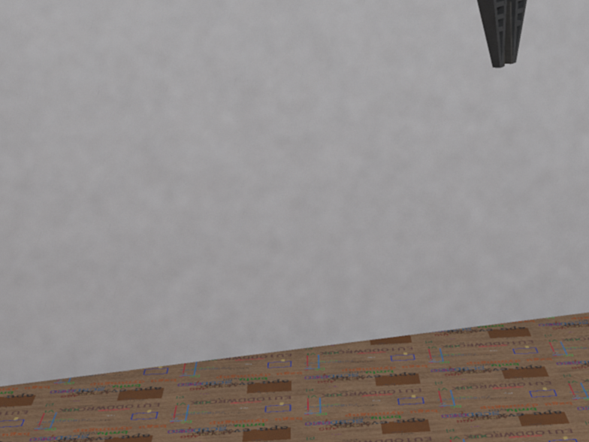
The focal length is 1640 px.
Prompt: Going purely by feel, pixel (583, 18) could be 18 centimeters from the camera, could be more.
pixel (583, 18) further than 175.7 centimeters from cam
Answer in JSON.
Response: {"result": true}

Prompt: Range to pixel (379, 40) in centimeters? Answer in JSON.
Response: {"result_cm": 360.2}

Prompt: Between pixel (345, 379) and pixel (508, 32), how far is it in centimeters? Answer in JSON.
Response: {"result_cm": 249.2}

